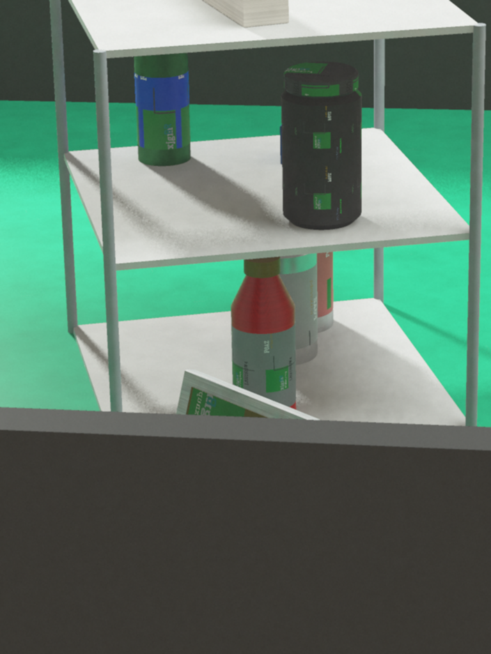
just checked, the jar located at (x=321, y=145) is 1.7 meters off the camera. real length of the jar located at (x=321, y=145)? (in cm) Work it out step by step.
Distance from the camera ≈ 170.0 cm (as stated)
Opposite edges: (321, 61), (321, 229)
Span in pixels = 229 - 61 = 168 px
Focal length ≈ 2140 px
Actual span = distance from the camera * span in pixels / focal length = 170.0 * 168 / 2140 = 13.3 cm
